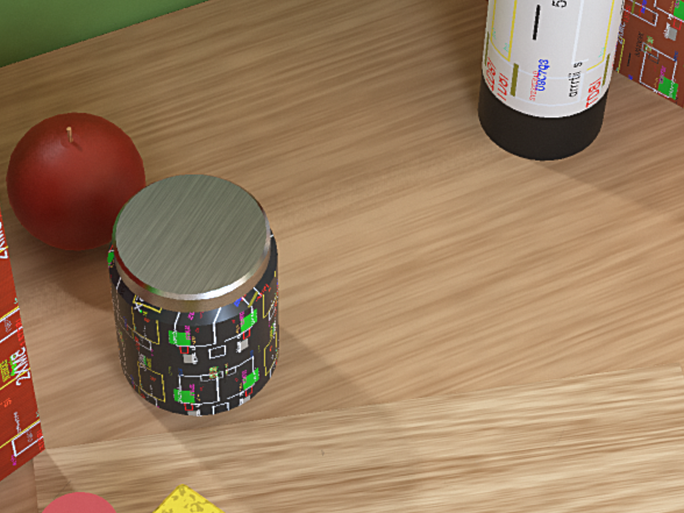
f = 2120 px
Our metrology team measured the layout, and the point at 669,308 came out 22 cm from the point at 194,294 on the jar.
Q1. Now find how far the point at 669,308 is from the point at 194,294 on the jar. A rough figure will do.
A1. 22 cm

